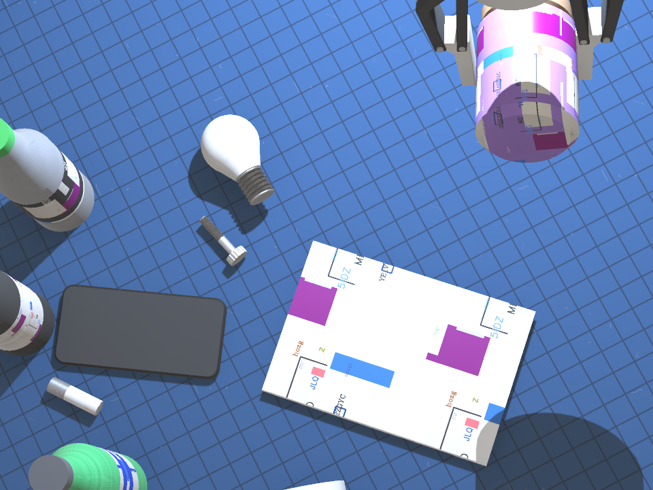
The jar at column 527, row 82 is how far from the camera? Maybe 41.9 in.
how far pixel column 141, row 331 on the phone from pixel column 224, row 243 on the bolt Approximately 4.3 in.
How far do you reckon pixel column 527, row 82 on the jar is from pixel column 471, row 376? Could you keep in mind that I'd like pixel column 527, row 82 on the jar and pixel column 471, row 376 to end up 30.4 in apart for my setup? My estimate is 15 in.
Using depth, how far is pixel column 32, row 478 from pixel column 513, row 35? Roughly 18.7 in.
